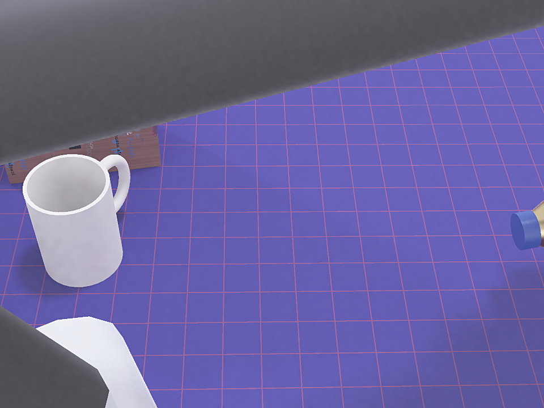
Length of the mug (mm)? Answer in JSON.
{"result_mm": 113}
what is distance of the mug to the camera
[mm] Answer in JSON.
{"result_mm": 633}
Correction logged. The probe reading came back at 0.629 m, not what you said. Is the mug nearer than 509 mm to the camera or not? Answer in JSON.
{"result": false}
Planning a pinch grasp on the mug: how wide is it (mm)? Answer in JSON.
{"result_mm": 69}
